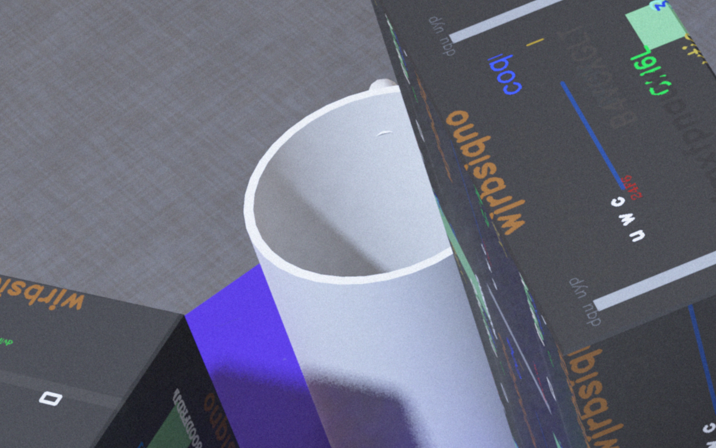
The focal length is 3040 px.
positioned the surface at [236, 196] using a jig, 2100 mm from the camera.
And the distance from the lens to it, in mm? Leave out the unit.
2100
